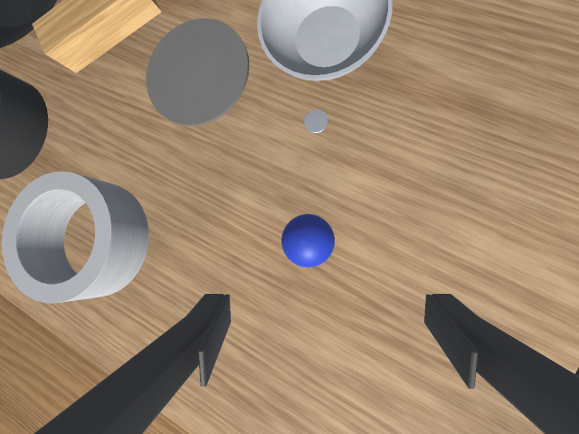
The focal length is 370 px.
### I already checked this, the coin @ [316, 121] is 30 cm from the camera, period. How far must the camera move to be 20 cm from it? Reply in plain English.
Going by the figure you gave, it's 10 cm.

